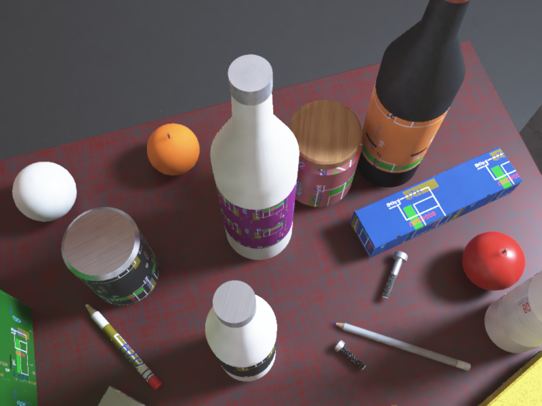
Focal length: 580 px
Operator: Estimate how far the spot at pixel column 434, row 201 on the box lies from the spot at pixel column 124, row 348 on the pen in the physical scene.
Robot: About 368 millimeters
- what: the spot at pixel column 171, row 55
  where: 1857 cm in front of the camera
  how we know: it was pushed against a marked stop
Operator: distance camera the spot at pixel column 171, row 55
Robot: I think there's been a mix-up: it looks like 1857 millimeters, not 1857 cm.
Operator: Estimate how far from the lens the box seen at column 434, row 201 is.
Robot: About 641 millimeters
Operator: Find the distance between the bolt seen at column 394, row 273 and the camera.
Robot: About 636 millimeters
